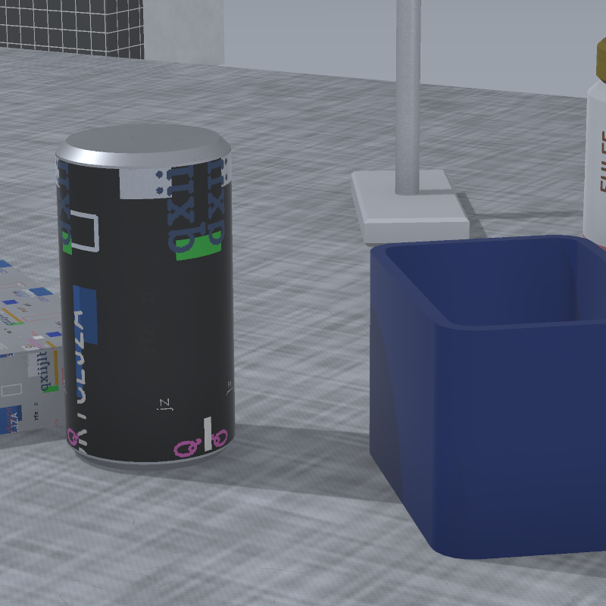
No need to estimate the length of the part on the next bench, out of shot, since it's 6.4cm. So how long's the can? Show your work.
Distance: about 77.6 cm
Edges: (142, 124), (152, 470)
Size in the image = sqrt((152 - 142)^2 + (470 - 124)^2) = 346 px
Focal length: about 2050 px
True size = distance * size in the image / focal length = 77.6 * 346 / 2050 = 13.1 cm
